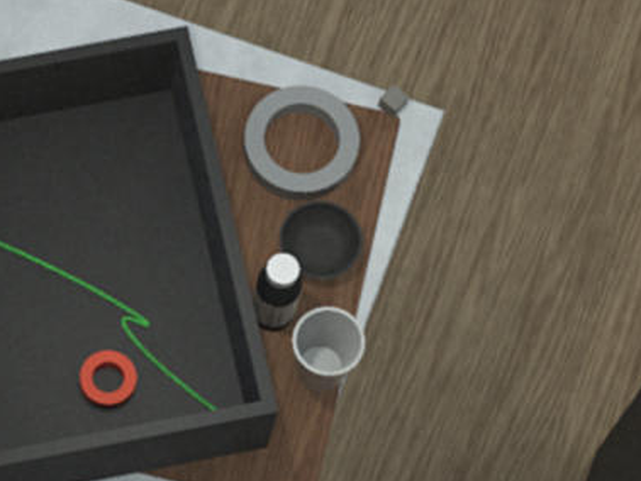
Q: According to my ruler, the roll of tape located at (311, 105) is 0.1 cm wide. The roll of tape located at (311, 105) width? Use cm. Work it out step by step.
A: 0.1 cm can't be right, so I'll go by the picture.
Distance from the camera: about 266.3 cm
Endpoints: (245, 132), (356, 154)
Span in pixels = sqrt((356 - 245)^2 + (154 - 132)^2) = 113 px
Focal length: about 2670 px
Physical span = distance from the camera * span in pixels / focal length = 266.3 * 113 / 2670 = 11.3 cm
